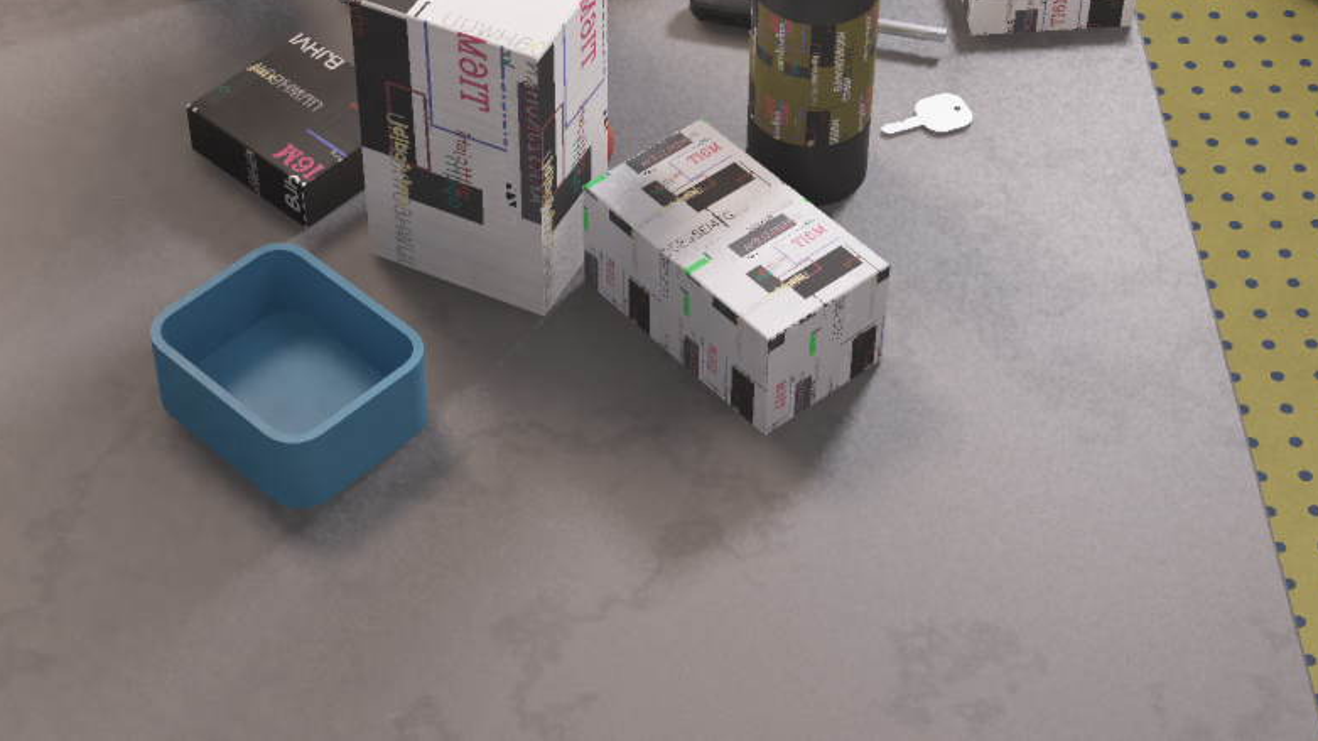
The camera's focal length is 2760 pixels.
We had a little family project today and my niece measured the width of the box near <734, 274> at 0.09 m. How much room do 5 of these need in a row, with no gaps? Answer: 0.45 m
